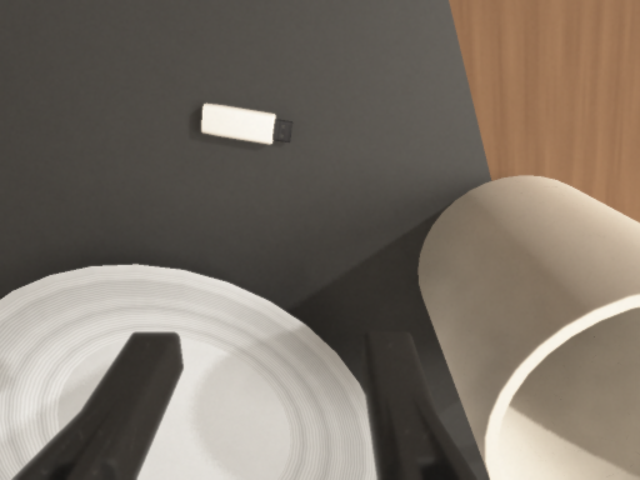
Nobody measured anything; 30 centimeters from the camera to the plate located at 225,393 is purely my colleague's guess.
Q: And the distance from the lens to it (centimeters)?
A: 22.6
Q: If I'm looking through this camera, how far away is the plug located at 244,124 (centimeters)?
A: 17.6
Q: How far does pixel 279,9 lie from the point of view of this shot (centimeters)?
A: 16.7
